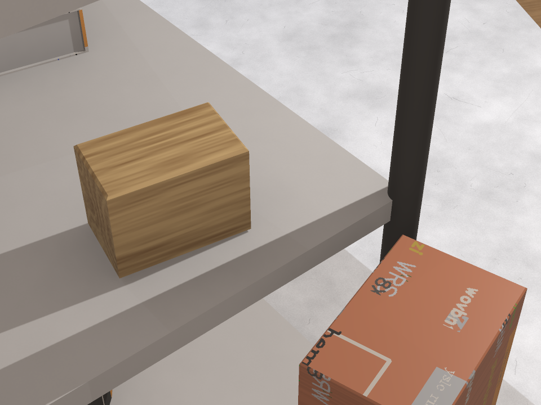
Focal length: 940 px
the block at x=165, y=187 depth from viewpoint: 0.4 m
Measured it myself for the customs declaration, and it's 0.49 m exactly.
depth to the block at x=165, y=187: 0.49 m
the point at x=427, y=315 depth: 0.52 m
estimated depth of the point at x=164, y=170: 0.49 m
